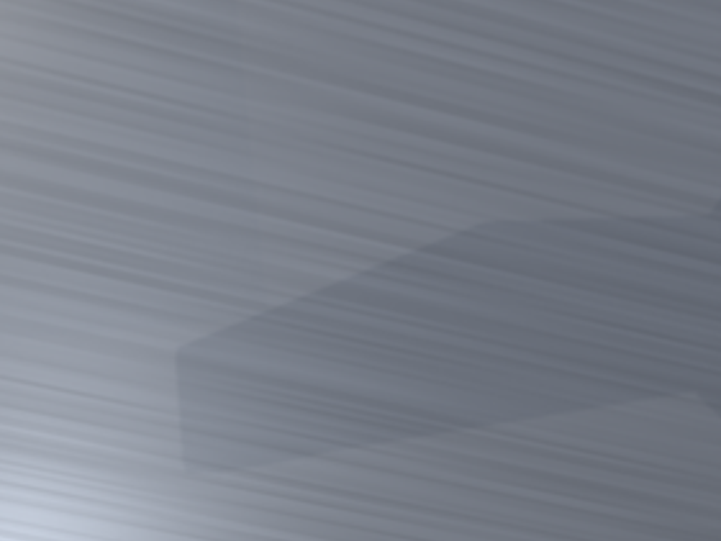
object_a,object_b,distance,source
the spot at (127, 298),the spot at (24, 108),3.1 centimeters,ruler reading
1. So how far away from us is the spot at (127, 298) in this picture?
The camera is separated from the spot at (127, 298) by 17 centimeters.
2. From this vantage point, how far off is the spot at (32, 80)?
The range from the camera to the spot at (32, 80) is 15.3 centimeters.
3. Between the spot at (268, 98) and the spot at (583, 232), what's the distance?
The segment joining the spot at (268, 98) and the spot at (583, 232) has a length of 4.7 centimeters.
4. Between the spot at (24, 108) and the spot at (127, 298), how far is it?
Straight-line distance, the spot at (127, 298) to the spot at (24, 108): 3.1 centimeters.
